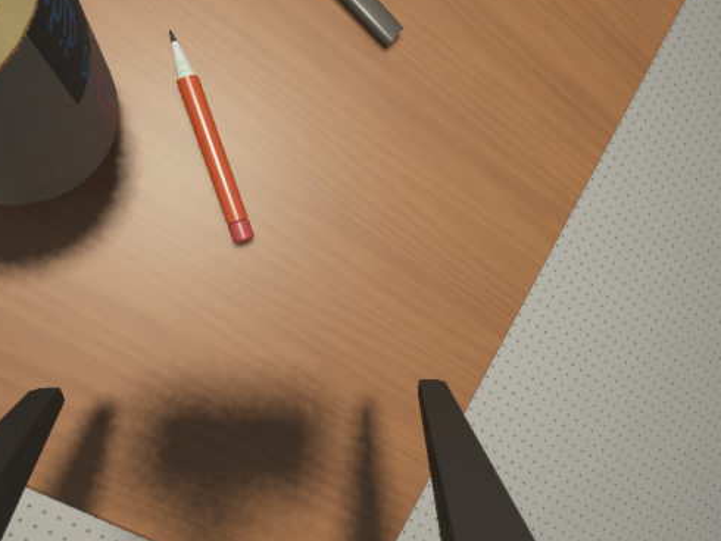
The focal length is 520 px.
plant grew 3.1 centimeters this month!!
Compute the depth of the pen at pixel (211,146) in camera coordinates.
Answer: 20 centimeters
